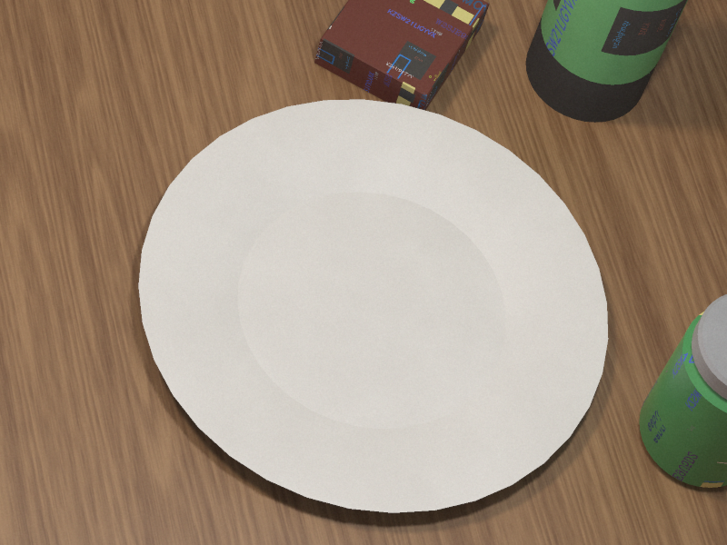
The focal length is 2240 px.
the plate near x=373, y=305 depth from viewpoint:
1.27 m
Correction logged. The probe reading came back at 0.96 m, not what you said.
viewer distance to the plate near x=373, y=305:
0.96 m
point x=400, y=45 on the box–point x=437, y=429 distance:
0.19 m
